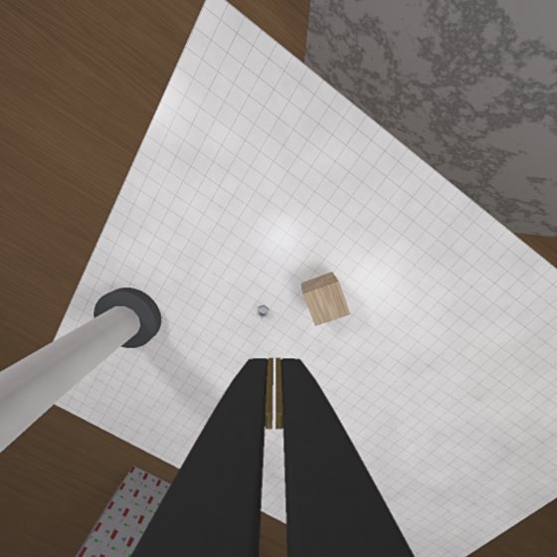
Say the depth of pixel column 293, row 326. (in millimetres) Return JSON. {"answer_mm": 351}
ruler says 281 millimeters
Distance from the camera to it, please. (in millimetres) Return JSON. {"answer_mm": 281}
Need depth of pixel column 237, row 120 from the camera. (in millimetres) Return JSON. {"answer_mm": 224}
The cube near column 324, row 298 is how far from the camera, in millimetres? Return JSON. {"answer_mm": 231}
